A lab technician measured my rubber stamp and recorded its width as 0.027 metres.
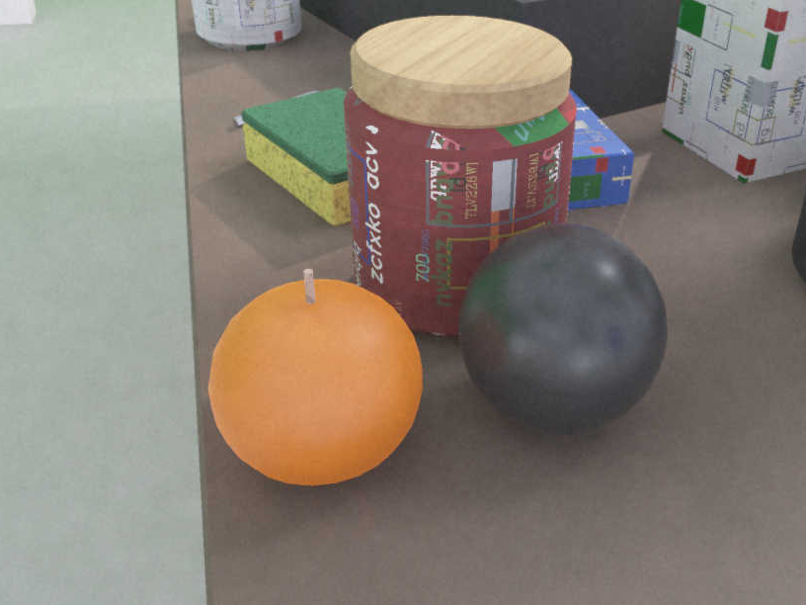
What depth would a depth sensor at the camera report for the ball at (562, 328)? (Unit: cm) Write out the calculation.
Physical size ~ 6.3 cm
Edge pixels: (466, 369), (658, 288)
Apparent size = sqrt((658 - 466)**2 + (369 - 288)**2) = 208 px
Focal length ~ 880 px
Depth = focal length * physical size / apparent size = 880 * 6.3 / 208 = 26.7 cm
